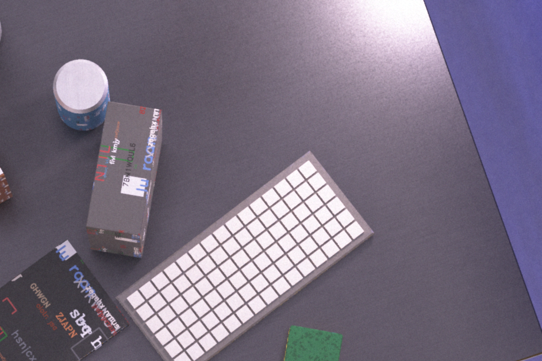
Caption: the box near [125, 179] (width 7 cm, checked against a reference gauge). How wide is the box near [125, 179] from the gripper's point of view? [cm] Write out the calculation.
True span = 7.0 cm (from the question)
No estimate is needed, so the answer is 7.0 cm.
